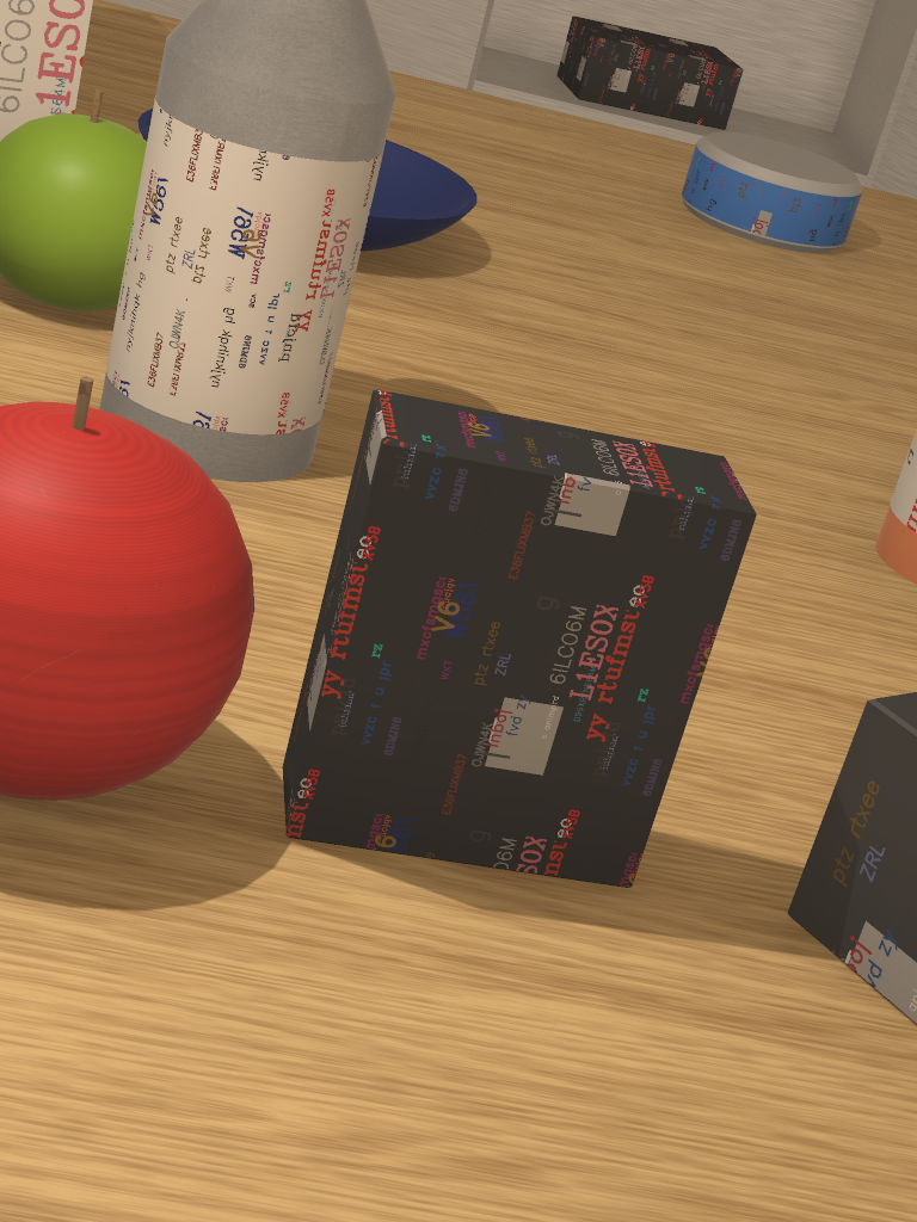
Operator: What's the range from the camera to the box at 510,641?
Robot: 41.4 centimeters
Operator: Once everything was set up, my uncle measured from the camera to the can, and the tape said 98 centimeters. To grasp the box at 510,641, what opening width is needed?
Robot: 7.9 centimeters
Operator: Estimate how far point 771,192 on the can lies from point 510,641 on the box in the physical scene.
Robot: 61.8 centimeters
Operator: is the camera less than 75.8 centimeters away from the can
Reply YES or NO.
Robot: NO
